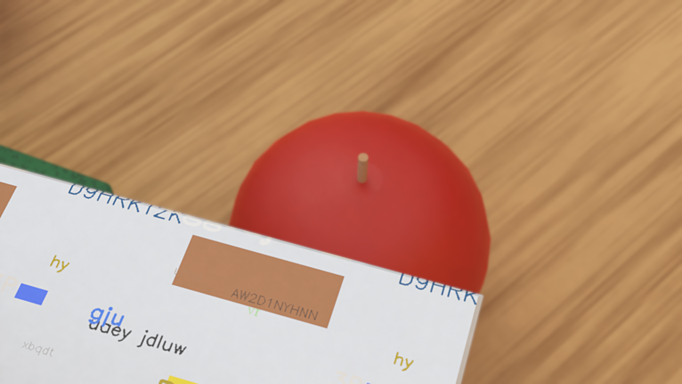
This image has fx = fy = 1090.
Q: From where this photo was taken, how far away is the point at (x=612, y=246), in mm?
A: 348 millimetres
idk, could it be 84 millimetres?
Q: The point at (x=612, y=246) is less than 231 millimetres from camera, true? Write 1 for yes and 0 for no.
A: 0
